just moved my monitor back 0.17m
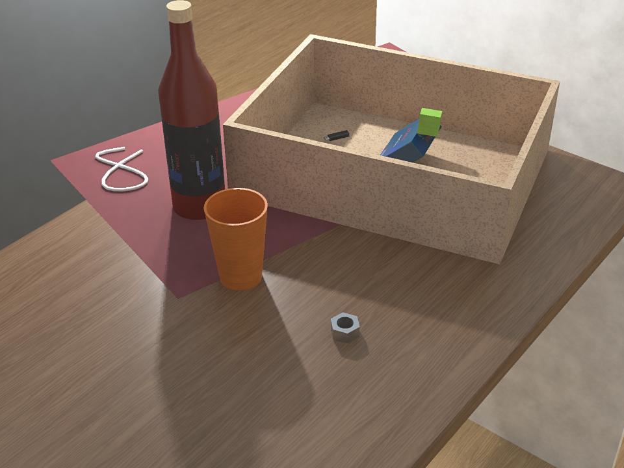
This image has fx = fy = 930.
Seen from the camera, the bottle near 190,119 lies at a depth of 1.198m.
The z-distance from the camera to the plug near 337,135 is 1.449m.
